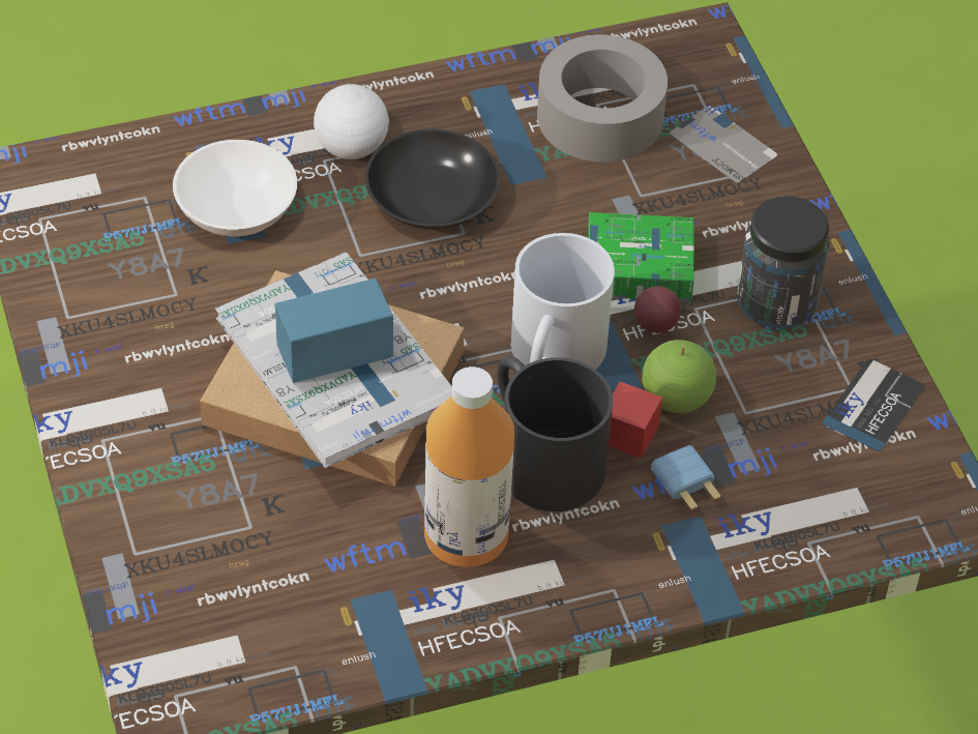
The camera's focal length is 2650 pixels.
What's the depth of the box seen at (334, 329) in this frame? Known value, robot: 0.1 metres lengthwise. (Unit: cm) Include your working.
Real size ≈ 10.0 cm (from the question)
Edge pixels: (278, 344), (392, 315)
Apparent size = √((392 - 278)² + (344 - 315)²) = 118 px
Distance = focal length · real size / apparent size = 2650 · 10.0 / 118 = 224.6 cm
